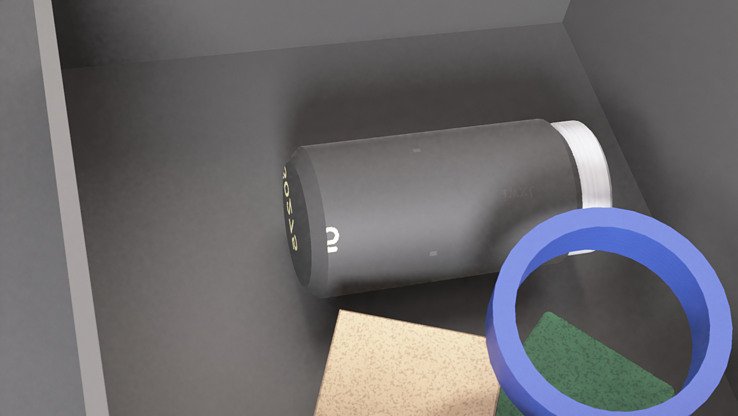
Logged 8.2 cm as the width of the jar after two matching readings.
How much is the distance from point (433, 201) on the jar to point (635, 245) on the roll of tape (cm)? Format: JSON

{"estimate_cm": 10.8}

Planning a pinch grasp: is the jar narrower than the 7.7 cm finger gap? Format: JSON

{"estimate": false}

